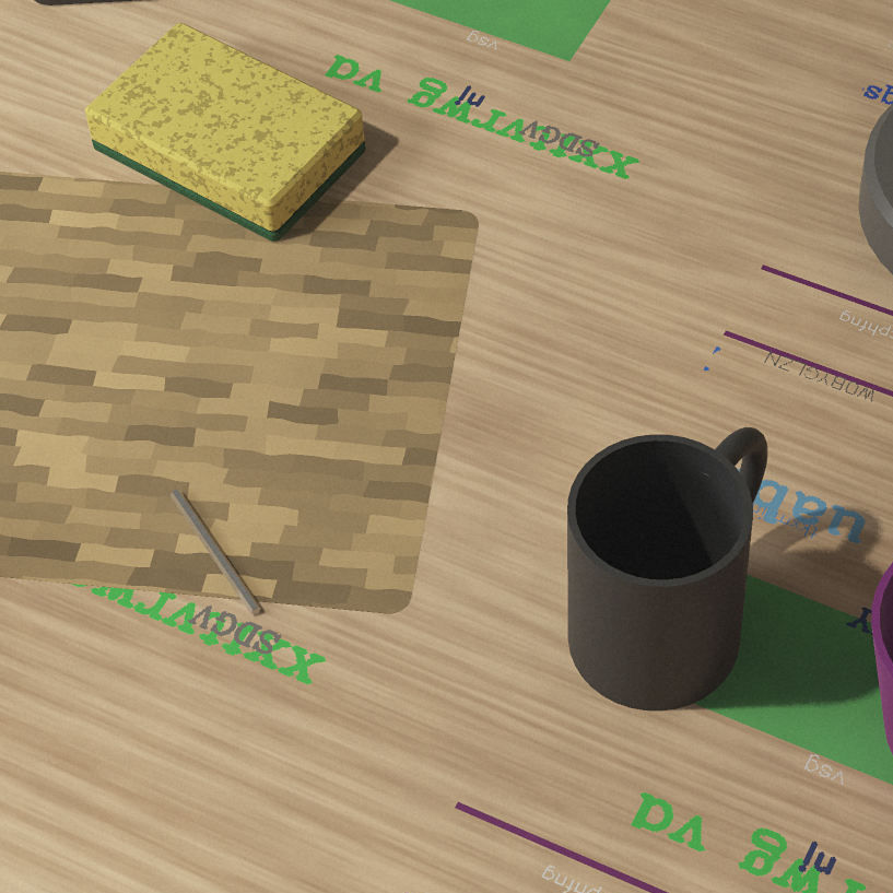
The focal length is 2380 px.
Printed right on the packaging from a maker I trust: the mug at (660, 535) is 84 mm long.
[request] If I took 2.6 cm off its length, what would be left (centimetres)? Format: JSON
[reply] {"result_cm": 5.8}
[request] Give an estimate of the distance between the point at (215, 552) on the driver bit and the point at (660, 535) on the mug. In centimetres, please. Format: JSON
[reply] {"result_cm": 13.9}
